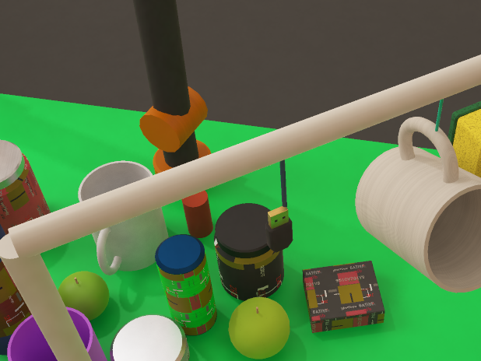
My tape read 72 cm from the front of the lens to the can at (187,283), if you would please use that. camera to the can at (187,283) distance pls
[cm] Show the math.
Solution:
Depth = 72.0 cm, as given
Answer: 72.0 cm
